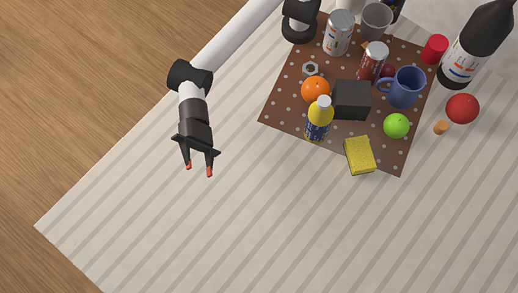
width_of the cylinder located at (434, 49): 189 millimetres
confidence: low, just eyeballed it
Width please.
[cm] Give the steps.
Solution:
Depth ~ 121.9 cm
Opposite edges: (426, 44), (443, 54)
Size in pixels = sqrt((443 - 426)**2 + (54 - 44)**2) = 20 px
Focal length ~ 490 px
Physical size = depth * size in pixels / focal length = 121.9 * 20 / 490 = 5.0 cm
